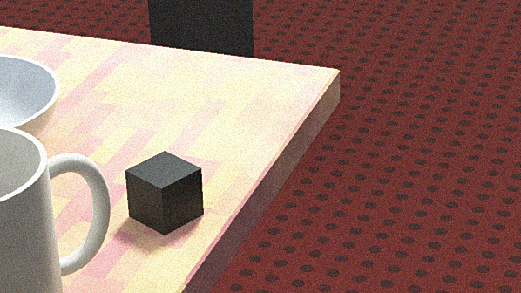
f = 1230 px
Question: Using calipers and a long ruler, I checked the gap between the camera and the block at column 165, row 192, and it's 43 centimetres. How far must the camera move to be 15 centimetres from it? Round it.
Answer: 28 centimetres

